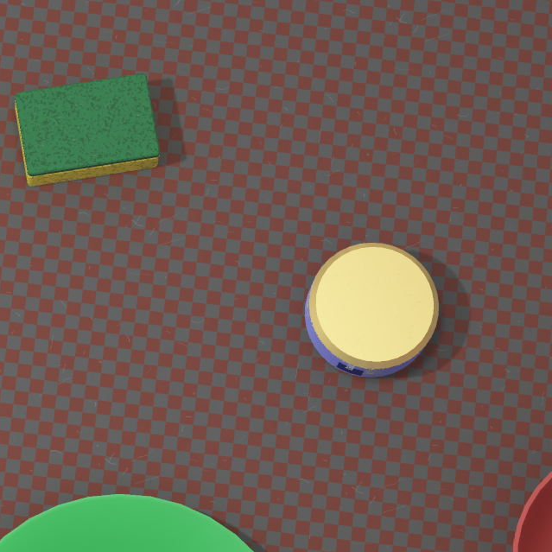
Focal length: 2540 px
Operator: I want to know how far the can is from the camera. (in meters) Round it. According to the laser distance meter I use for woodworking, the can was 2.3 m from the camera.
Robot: I'll go with the given 2.3 m.
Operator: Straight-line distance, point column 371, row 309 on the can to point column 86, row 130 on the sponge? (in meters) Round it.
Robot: 0.3 m
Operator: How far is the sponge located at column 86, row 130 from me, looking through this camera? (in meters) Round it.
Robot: It's 2.3 m away.
